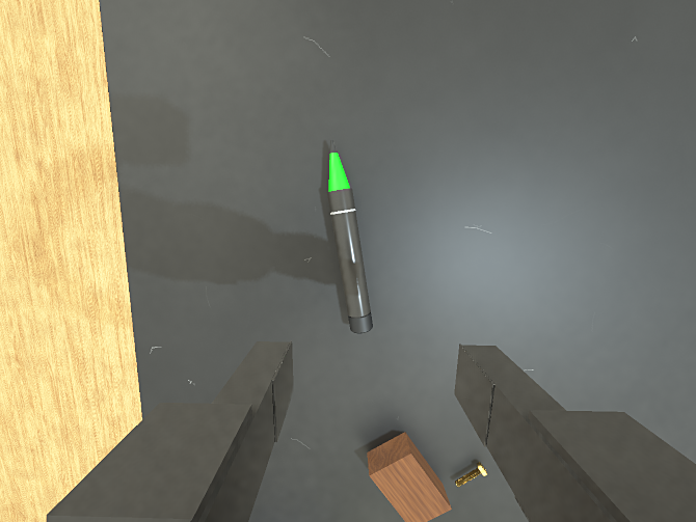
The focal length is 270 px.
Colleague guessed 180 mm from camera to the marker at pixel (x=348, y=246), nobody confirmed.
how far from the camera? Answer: Approximately 174 mm.
